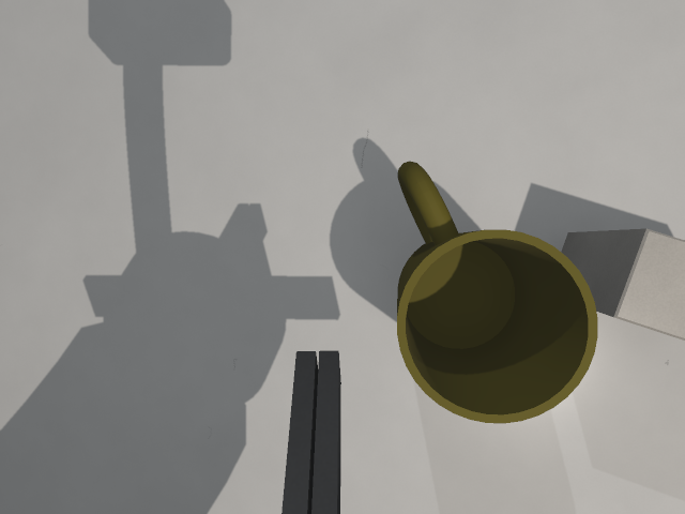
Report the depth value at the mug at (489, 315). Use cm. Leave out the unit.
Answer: 25.6
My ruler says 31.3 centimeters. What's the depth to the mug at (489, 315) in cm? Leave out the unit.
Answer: 31.3
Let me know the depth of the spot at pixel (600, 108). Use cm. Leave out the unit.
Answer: 30.5
